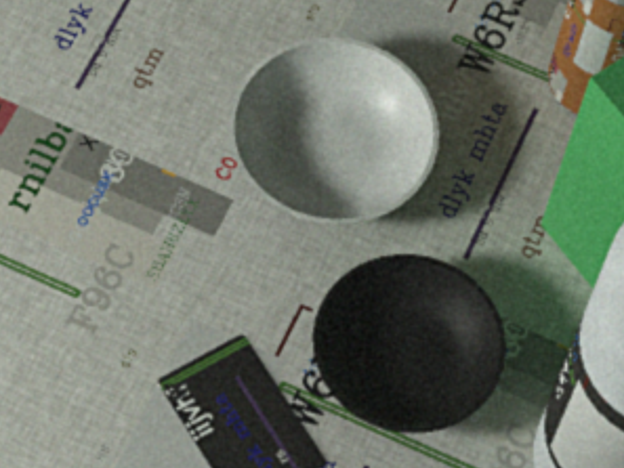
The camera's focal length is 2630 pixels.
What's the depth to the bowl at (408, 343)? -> 1407 mm.
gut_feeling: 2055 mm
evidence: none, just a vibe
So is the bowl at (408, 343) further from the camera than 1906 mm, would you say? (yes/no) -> No.
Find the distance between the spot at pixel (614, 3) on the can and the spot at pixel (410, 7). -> 172 mm.
